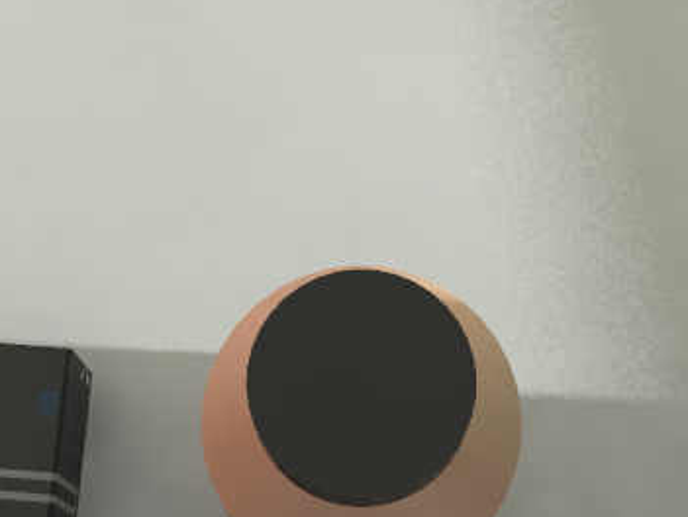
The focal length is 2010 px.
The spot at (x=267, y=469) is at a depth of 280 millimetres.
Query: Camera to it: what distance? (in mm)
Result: That's 280 millimetres.
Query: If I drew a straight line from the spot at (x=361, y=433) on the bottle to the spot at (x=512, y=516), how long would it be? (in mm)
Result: 130 millimetres
